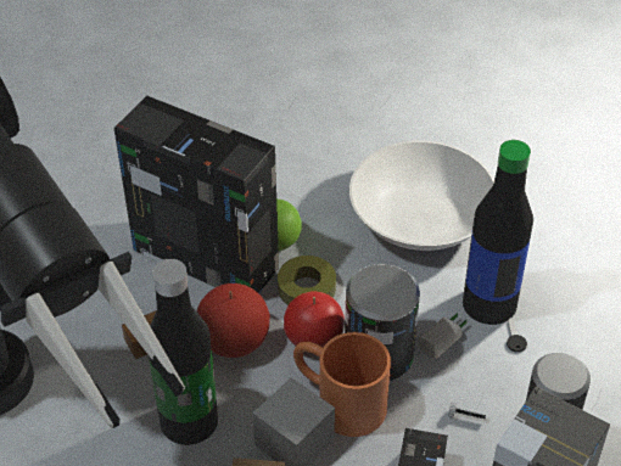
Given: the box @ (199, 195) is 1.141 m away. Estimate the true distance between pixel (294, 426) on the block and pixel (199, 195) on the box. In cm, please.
23.6
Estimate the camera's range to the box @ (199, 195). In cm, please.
114.1
